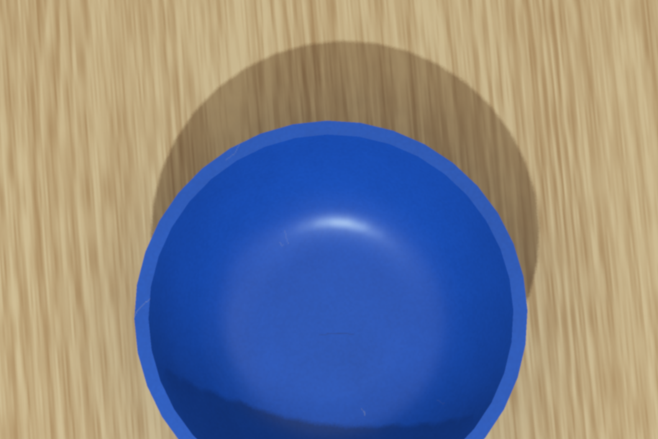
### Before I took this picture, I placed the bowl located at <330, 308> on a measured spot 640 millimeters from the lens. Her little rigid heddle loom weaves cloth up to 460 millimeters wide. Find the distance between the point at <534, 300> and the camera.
645 millimeters

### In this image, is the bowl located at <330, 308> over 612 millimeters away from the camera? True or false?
true

